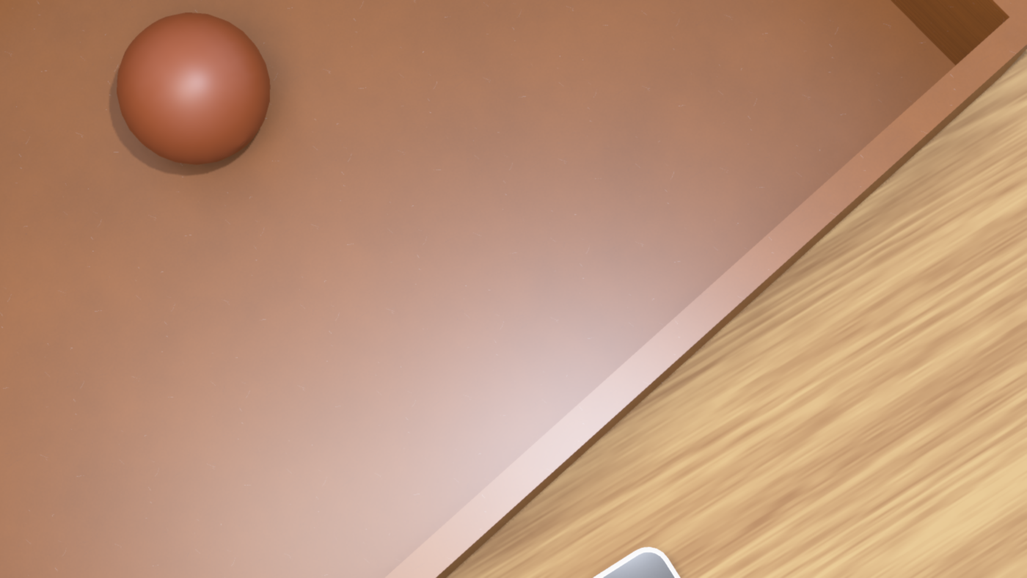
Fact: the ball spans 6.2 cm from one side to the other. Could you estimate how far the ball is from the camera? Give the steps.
Real size = 6.2 cm, as given
Opposite edges: (117, 88), (269, 88)
Size in pixels = 269 - 117 = 152 px
Focal length ≈ 1620 px
Distance = focal length × real size / size in pixels = 1620 × 6.2 / 152 = 66.1 cm
